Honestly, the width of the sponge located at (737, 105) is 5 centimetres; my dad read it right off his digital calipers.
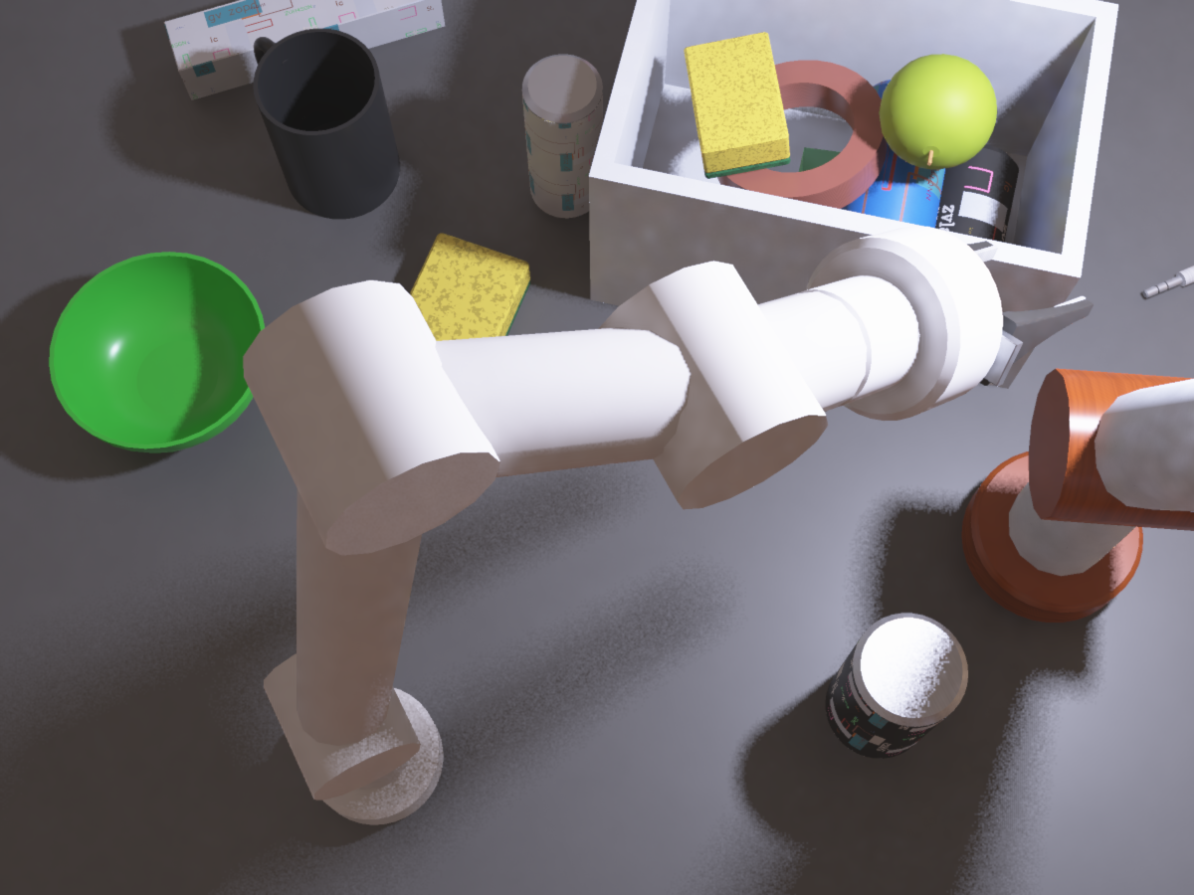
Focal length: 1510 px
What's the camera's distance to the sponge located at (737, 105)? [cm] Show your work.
Real size = 5.0 cm (your figure)
Edge pixels: (695, 113), (780, 97)
Size in pixels = √((780 − 695)² + (113 − 97)²) = 86 px
Distance = focal length × real size ÷ size in pixels = 1510 × 5.0 ÷ 86 = 87.8 cm
